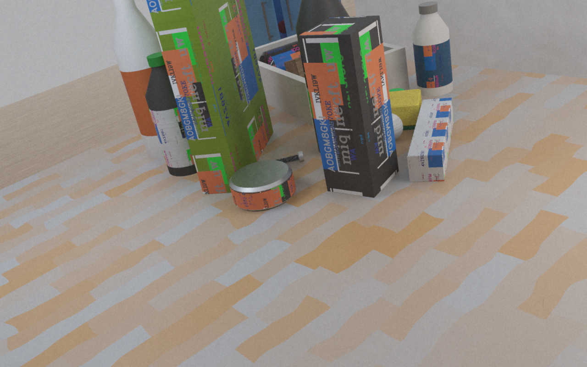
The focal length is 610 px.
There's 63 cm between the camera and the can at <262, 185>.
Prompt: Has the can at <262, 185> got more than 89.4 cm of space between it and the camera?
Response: no

